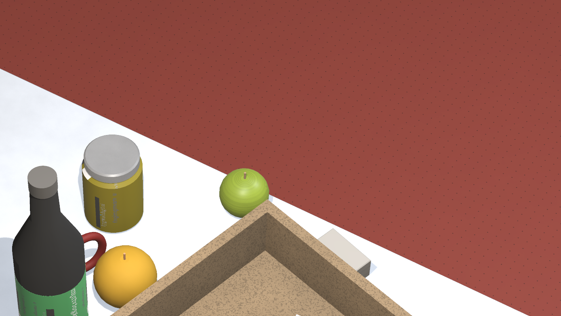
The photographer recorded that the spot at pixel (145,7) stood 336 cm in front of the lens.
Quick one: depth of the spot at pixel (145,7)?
336 cm.
